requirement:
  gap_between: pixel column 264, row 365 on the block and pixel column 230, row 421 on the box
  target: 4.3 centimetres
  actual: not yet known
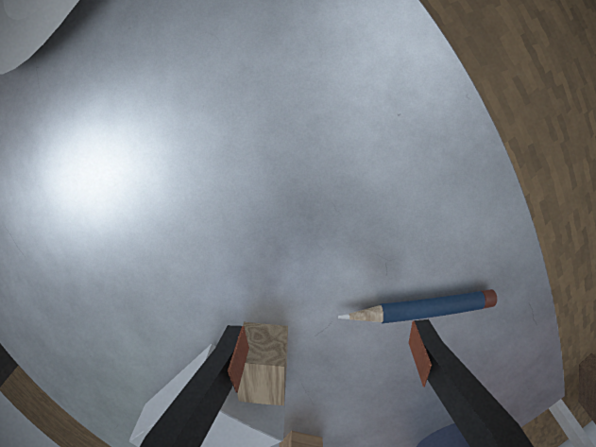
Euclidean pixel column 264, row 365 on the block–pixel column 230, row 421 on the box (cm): 5.8
